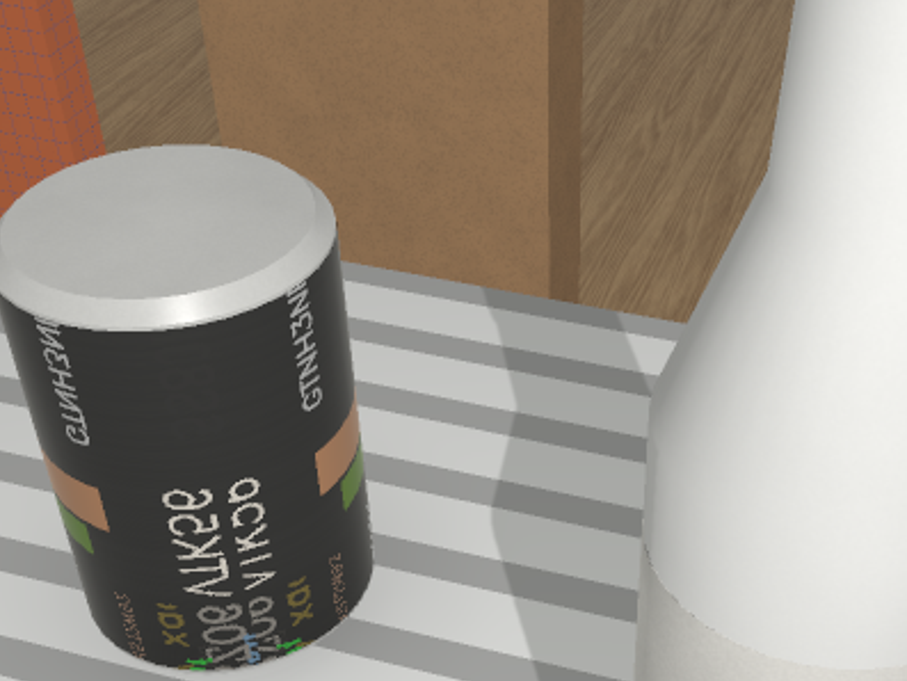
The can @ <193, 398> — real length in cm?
Approx. 12.5 cm.
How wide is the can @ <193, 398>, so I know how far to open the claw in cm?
Approx. 7.1 cm.
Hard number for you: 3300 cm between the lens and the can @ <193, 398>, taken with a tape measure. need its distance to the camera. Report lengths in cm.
3300 cm can't be right. It looks like about 29.7 cm.
